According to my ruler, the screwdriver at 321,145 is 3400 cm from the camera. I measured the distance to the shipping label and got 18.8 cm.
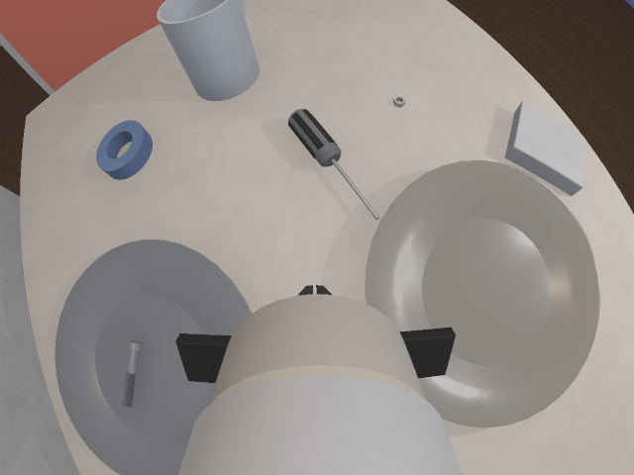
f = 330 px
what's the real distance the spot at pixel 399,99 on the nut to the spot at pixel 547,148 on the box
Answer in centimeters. 14.6 cm
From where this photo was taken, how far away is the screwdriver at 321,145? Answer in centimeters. About 24.7 cm, going by the photo. Is 3400 cm a typo?
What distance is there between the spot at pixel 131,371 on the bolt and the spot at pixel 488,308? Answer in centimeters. 27.8 cm
